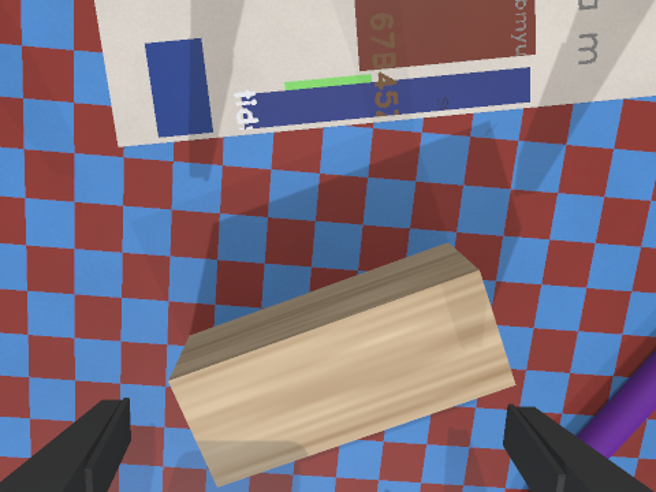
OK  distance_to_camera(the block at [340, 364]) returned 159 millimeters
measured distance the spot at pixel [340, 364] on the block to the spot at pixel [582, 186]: 93 millimeters
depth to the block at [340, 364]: 159 millimeters
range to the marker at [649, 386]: 190 millimeters
